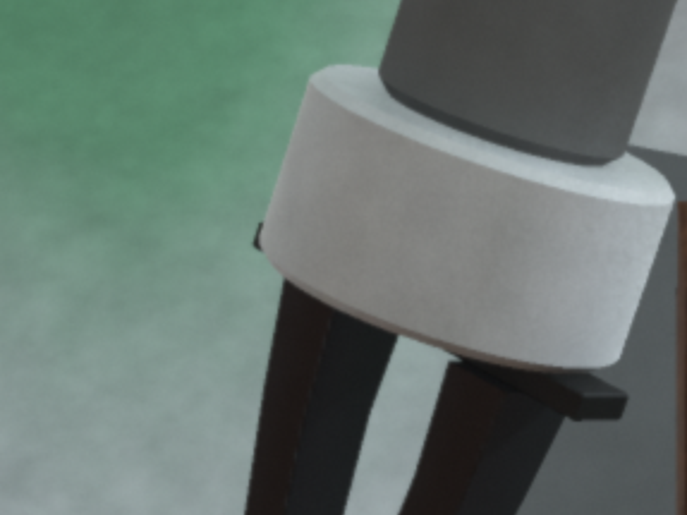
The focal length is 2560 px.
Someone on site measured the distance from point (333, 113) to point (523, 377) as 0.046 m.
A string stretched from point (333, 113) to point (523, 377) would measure 0.046 m.
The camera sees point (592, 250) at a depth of 0.356 m.
